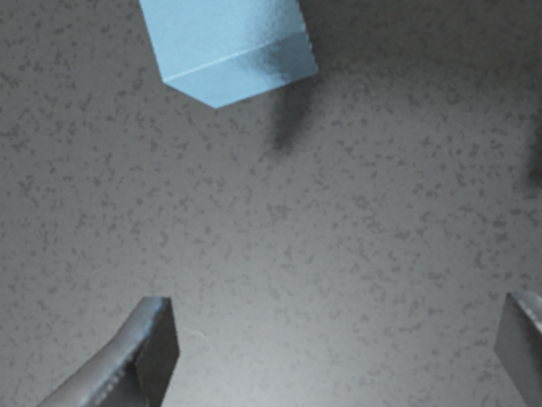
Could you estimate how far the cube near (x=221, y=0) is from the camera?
The camera is 12 centimetres from the cube near (x=221, y=0).
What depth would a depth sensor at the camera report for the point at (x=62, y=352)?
20 centimetres.
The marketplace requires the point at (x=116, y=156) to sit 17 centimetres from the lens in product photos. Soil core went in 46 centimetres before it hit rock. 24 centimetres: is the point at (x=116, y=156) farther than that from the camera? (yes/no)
No
